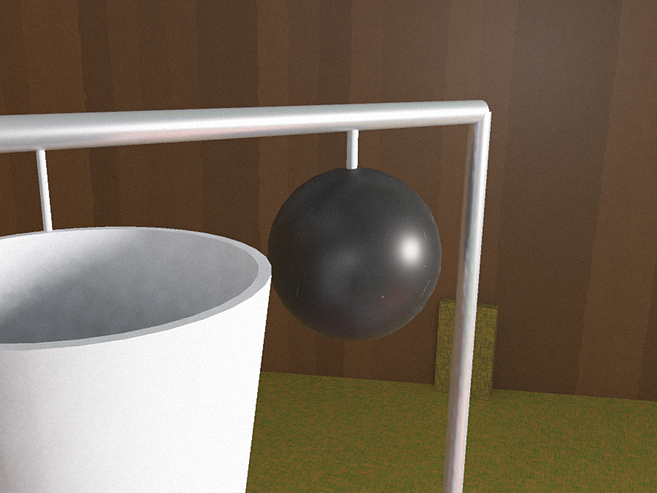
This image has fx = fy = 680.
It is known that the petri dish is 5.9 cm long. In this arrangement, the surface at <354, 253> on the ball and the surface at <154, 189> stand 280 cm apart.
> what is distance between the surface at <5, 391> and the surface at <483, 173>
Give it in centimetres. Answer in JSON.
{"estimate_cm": 22.7}
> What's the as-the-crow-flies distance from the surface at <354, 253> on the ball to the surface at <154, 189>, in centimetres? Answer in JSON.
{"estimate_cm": 280}
